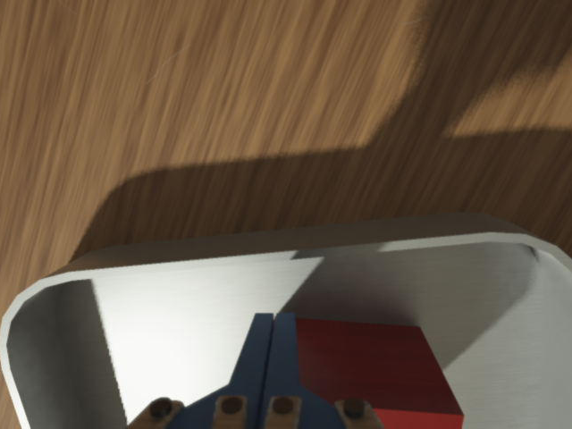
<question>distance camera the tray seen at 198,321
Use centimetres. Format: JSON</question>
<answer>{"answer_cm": 17}</answer>
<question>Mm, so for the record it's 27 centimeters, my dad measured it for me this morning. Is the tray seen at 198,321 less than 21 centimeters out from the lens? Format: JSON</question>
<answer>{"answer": false}</answer>
